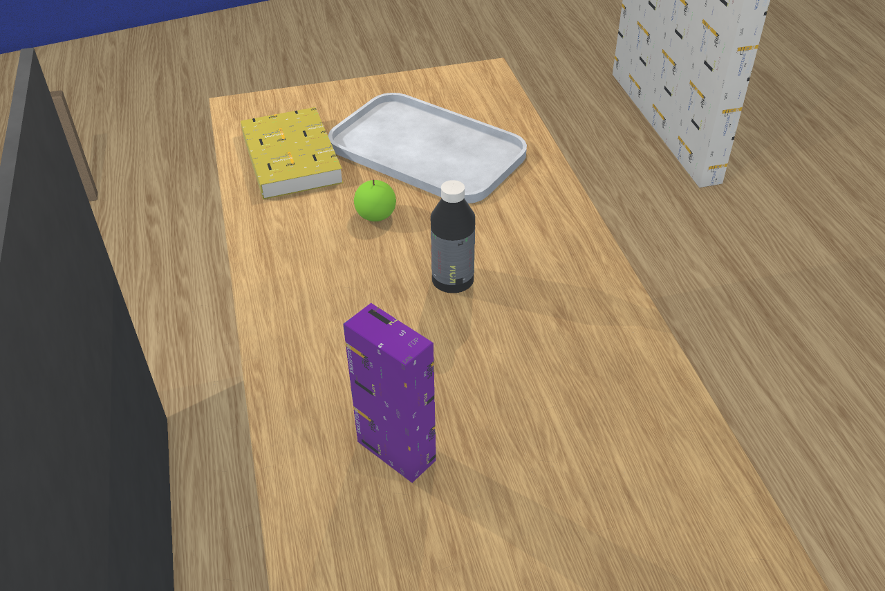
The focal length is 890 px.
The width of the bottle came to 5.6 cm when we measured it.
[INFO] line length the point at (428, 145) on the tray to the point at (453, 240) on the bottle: 35.7 cm
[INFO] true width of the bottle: 5.6 cm
